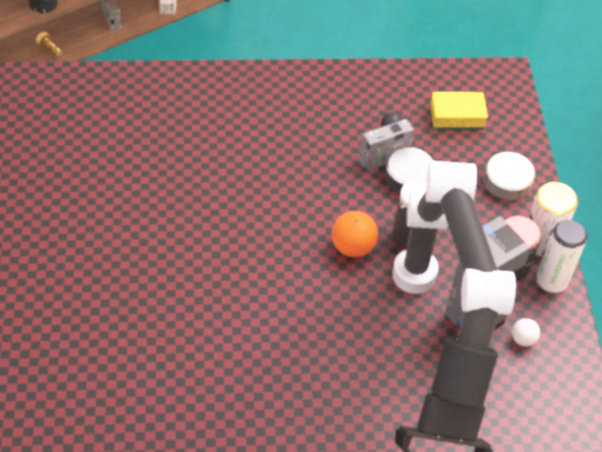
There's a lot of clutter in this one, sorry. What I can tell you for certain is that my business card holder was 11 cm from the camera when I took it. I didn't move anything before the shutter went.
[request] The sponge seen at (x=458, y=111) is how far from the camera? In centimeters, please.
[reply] roughly 205 cm
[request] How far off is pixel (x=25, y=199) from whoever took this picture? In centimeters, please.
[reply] roughly 193 cm
